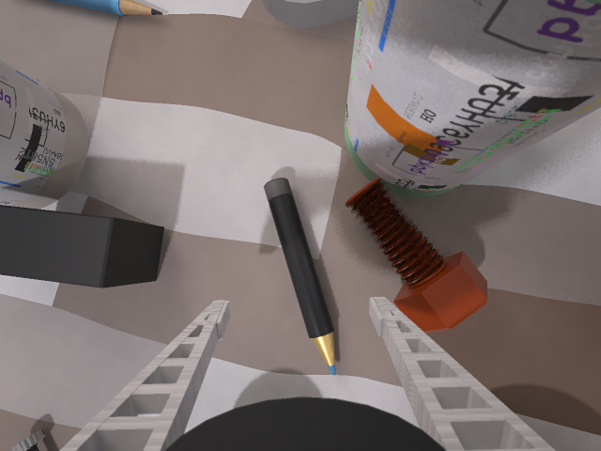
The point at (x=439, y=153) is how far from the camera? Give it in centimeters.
9.8 cm
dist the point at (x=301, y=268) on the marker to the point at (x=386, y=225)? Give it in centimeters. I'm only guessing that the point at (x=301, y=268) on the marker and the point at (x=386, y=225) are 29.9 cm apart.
4.1 cm
